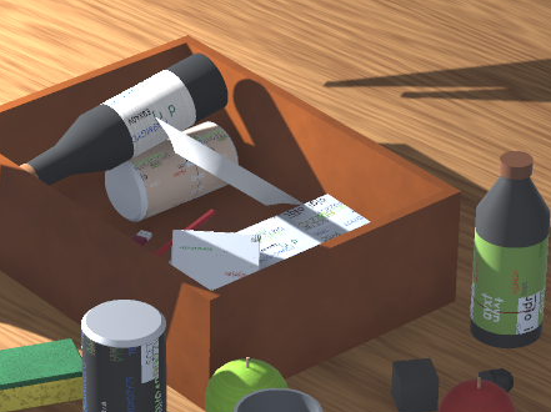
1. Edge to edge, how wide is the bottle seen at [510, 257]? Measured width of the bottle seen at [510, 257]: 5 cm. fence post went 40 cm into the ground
5 cm
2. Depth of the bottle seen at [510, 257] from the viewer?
218 cm
